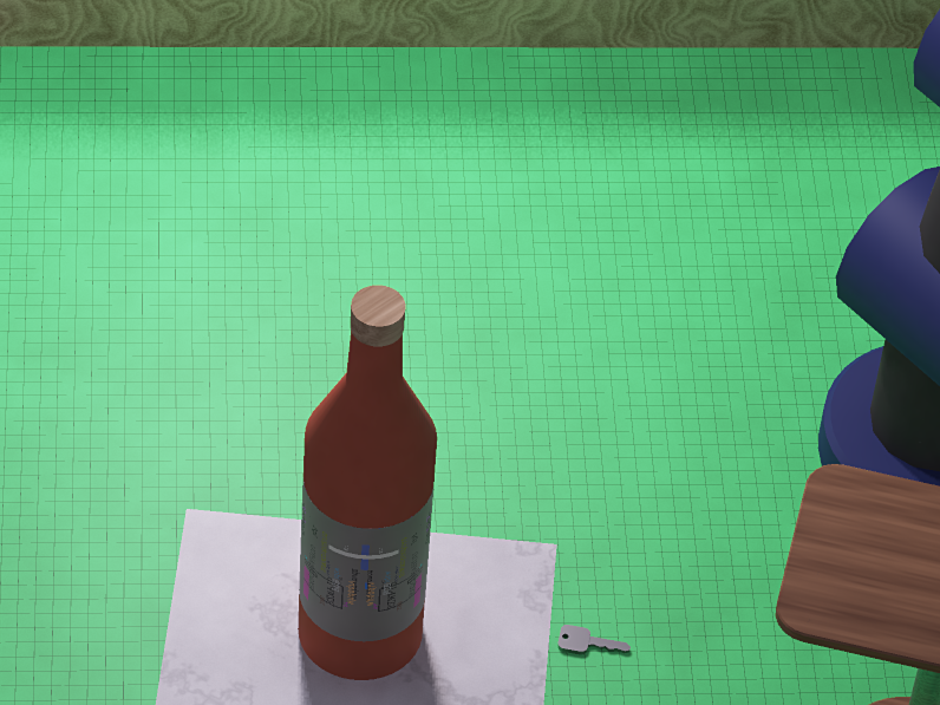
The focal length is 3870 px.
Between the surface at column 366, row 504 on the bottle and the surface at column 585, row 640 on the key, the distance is 0.22 m.
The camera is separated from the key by 2.35 m.
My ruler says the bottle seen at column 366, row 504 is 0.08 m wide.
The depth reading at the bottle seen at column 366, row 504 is 2.35 m.
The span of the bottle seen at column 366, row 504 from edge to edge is 0.08 m.
